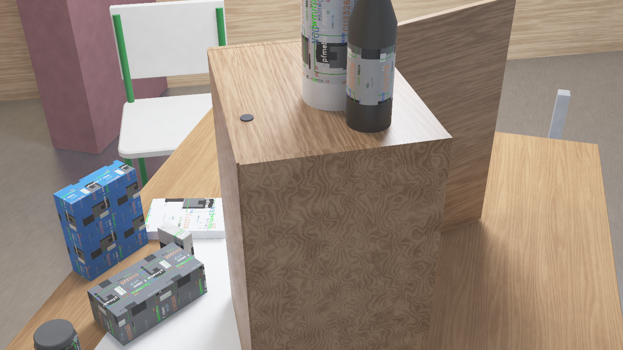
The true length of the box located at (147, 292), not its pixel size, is 0.224 m.
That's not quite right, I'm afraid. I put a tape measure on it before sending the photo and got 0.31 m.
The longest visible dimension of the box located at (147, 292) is 0.31 m.
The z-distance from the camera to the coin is 1.256 m.
